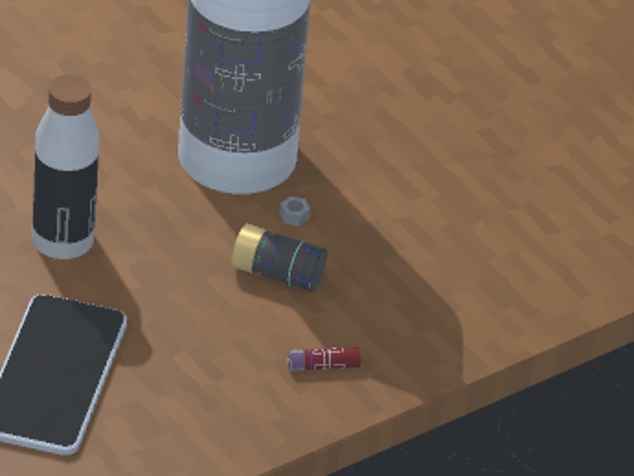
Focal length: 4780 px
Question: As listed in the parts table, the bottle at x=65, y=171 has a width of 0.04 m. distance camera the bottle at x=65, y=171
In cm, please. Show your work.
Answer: Real size = 4.0 cm (your figure)
Edges: (36, 165), (97, 168)
Apparent size = sqrt((97 - 36)^2 + (168 - 165)^2) = 61 px
Distance from the camera = focal length * real size / apparent size = 4780 * 4.0 / 61 = 313.4 cm
